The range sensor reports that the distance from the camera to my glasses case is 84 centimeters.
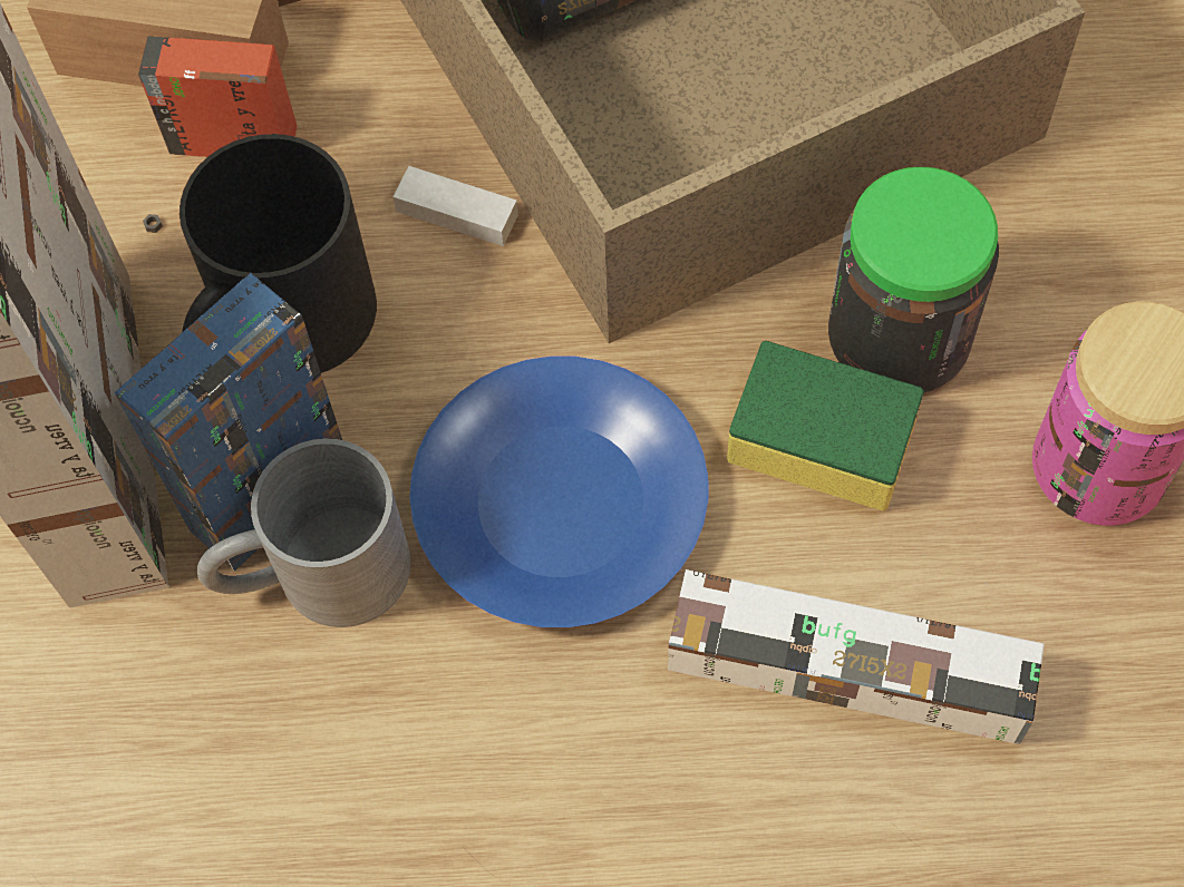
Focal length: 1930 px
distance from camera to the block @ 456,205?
113.2 centimeters.
